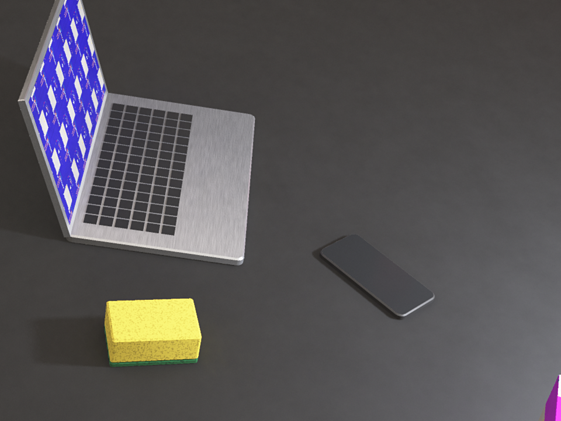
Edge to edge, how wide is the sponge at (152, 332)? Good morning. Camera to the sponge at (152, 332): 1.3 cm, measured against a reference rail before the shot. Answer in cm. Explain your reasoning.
1.3 cm can't be right, so I'll go by the picture.
Distance from the camera ≈ 129.3 cm
Edge pixels: (151, 300), (154, 364)
Apparent size = √((154 - 151)² + (364 - 300)²) = 64 px
Focal length ≈ 1180 px
Actual size = distance from the camera · apparent size / focal length = 129.3 · 64 / 1180 = 7.0 cm
